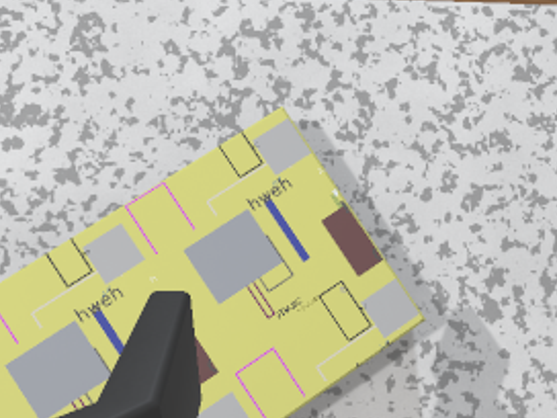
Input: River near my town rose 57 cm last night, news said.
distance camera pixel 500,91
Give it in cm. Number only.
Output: 24.7
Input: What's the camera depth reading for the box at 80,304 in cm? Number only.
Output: 21.4
